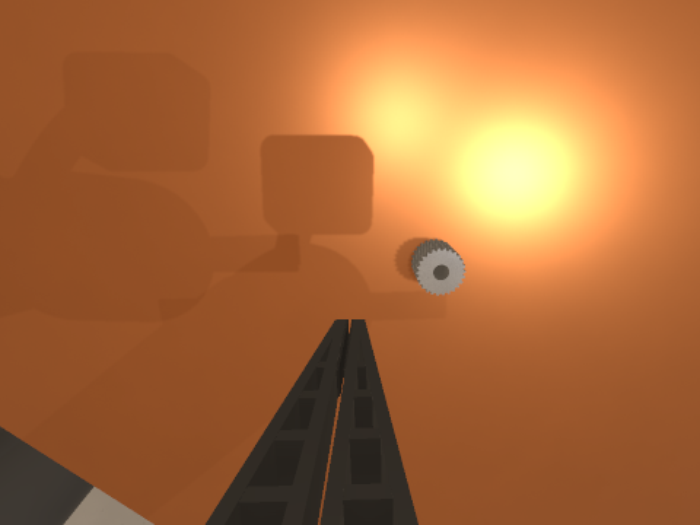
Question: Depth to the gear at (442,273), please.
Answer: Around 6.9 inches.

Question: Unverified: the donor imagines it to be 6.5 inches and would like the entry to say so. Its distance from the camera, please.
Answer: Around 6.9 inches.

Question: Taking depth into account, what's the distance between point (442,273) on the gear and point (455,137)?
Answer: Looks like 2.5 inches.

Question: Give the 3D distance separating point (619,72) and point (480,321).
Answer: Roughly 5.3 inches.

